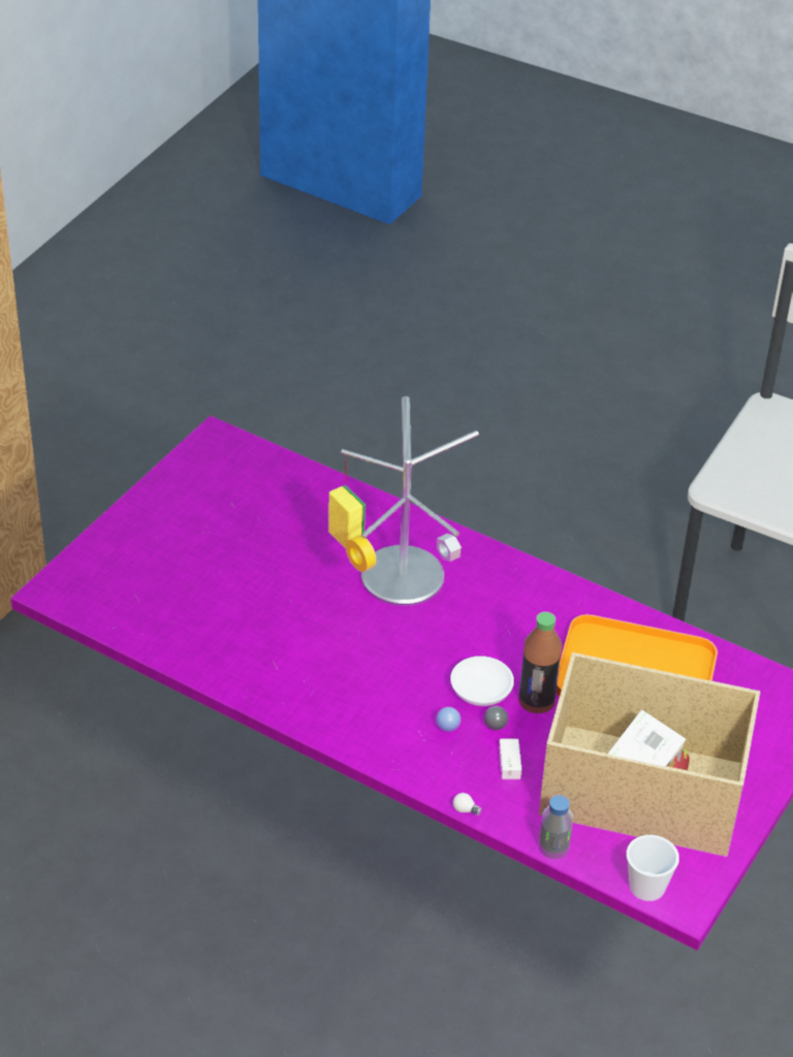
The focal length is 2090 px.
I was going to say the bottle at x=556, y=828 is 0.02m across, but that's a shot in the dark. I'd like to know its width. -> ~0.05m.
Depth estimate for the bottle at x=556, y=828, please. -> ~3.19m.
